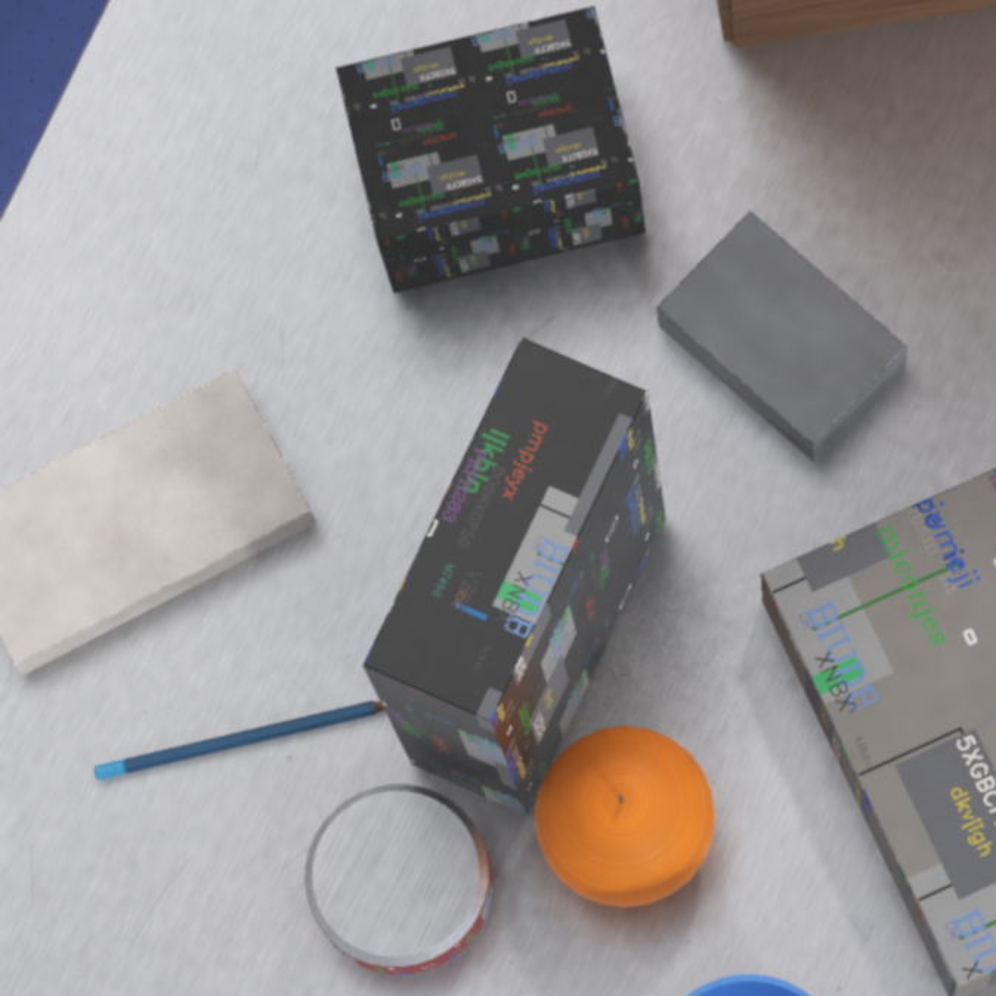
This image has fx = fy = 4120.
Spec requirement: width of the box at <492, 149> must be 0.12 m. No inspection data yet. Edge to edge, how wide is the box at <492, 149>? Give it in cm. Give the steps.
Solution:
Depth ≈ 194.2 cm
Edges: (363, 180), (623, 118)
Span in pixels = √((623 − 363)² + (180 − 118)²) = 267 px
Real span = depth × span in pixels / focal length = 194.2 × 267 / 4120 = 12.6 cm
